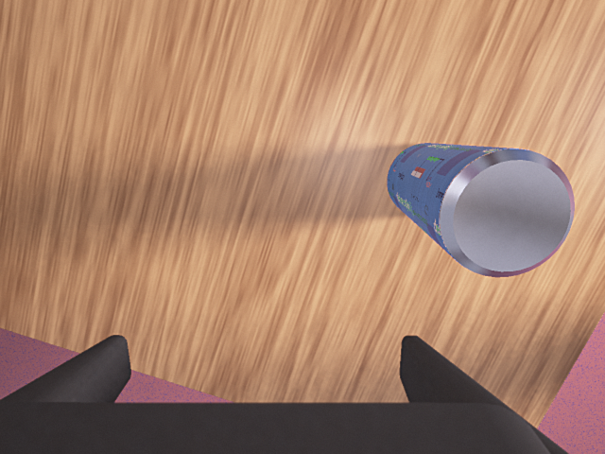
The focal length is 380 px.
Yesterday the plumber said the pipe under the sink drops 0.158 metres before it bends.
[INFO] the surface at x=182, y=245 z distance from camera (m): 0.3
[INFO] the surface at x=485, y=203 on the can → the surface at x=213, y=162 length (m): 0.197
